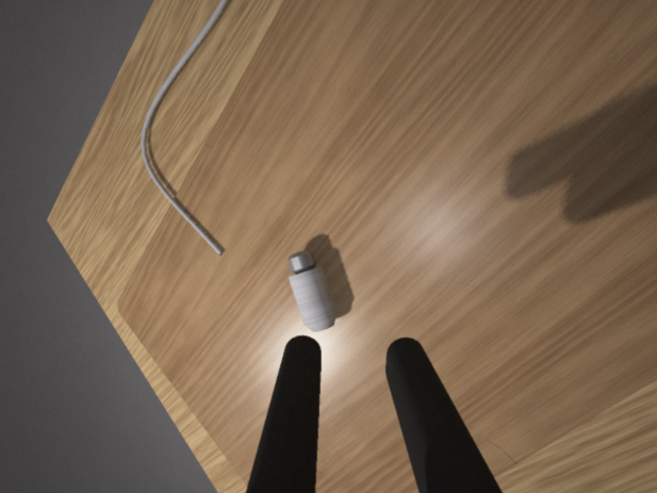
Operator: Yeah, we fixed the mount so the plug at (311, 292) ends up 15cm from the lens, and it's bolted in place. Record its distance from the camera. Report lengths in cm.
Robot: 15cm
